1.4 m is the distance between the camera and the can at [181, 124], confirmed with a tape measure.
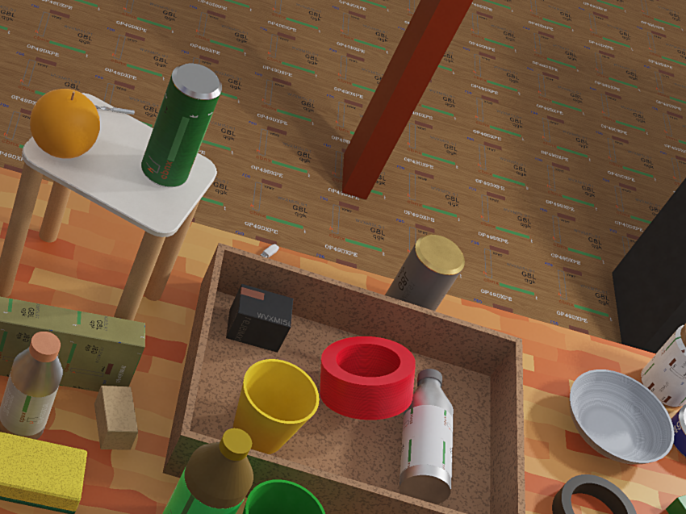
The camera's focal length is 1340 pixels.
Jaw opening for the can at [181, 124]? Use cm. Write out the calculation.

Depth = 140.0 cm (from the question)
Edges: (157, 117), (204, 133)
Span in pixels = √((204 − 157)² + (133 − 117)²) = 50 px
Physical span = depth × span in pixels / focal length = 140.0 × 50 / 1340 = 5.2 cm
